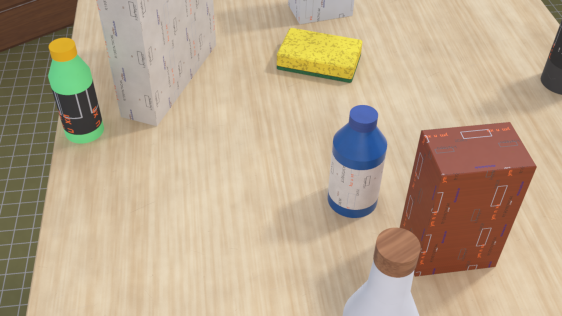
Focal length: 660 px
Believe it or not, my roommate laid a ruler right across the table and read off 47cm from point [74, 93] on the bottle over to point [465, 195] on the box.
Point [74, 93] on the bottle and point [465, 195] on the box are 47cm apart.
